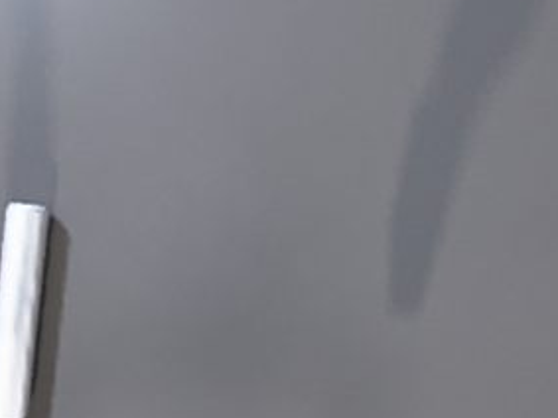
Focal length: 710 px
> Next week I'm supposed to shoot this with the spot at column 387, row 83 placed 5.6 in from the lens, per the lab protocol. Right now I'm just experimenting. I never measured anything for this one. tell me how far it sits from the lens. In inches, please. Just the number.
6.5
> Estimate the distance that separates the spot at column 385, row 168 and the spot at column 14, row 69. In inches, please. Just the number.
3.5
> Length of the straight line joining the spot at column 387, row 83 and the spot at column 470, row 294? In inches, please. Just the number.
2
